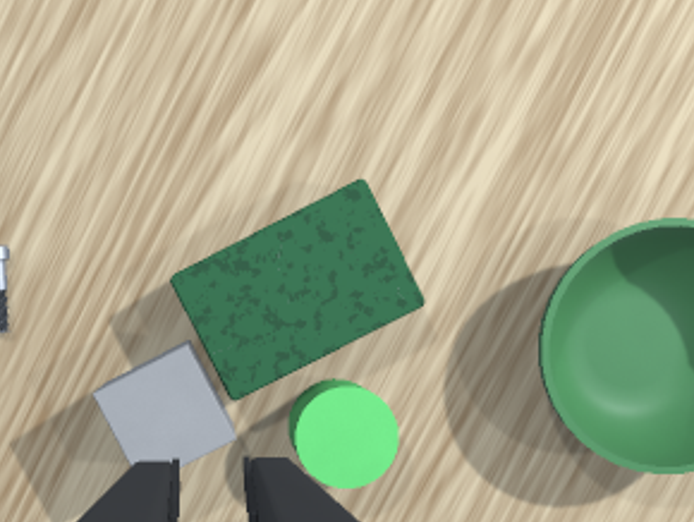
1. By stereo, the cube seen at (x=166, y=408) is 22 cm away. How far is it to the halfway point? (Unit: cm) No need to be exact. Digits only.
11
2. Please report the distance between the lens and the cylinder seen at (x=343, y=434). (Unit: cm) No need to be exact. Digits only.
24
